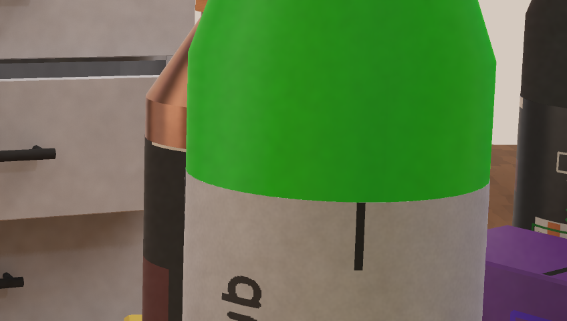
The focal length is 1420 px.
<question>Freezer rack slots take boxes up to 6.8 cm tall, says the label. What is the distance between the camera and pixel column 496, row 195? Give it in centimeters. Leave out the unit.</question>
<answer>418.8</answer>
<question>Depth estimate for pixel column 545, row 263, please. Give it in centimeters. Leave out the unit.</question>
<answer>33</answer>
